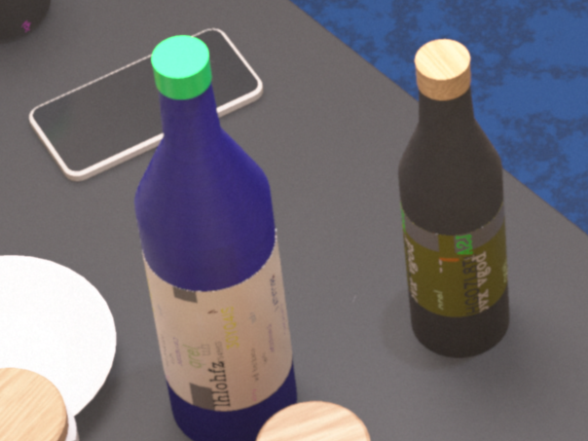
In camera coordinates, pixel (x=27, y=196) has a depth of 2.06 m.
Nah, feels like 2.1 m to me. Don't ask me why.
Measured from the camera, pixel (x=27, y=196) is 2.06 m away.
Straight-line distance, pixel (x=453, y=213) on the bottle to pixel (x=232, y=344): 0.15 m.
